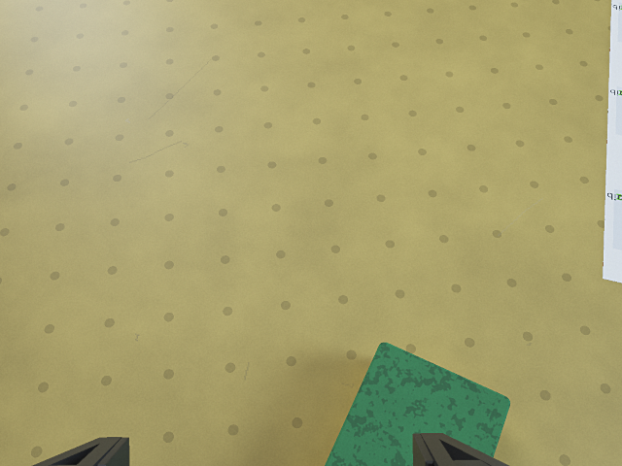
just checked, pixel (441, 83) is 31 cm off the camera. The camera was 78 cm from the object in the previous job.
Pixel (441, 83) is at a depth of 31 cm.
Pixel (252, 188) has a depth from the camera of 28 cm.
